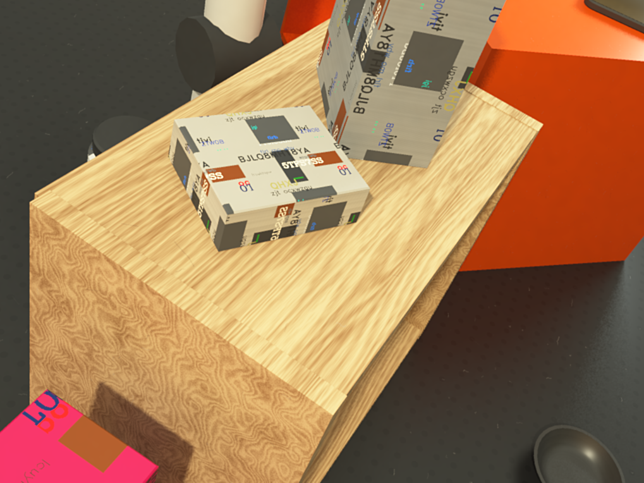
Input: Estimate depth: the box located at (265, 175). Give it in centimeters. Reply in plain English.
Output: The depth is 37.1 cm.
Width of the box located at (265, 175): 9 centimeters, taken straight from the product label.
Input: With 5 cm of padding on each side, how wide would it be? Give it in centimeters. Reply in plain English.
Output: Going by the figure you gave, it's 19 cm.
